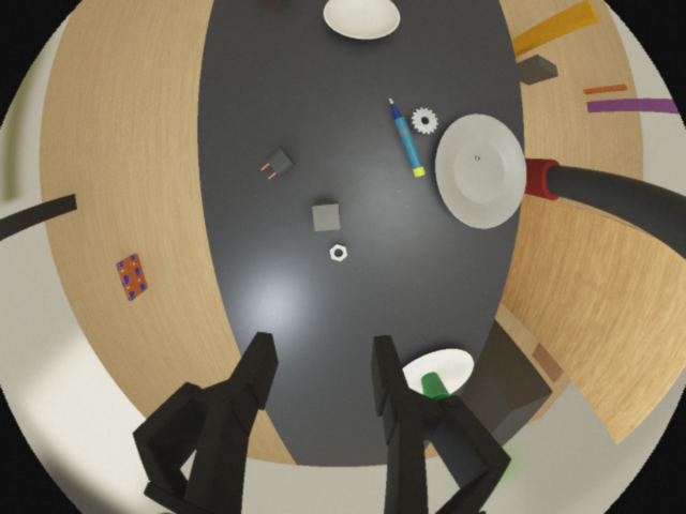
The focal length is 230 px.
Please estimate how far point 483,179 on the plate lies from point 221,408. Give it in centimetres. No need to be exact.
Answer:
45cm
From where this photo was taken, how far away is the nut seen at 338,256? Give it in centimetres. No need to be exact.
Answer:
38cm
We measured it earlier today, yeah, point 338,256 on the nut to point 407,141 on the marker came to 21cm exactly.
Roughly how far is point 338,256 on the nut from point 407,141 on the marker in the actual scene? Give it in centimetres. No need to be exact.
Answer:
21cm
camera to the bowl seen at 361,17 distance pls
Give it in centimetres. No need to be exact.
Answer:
22cm
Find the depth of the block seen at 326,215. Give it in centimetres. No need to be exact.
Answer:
32cm
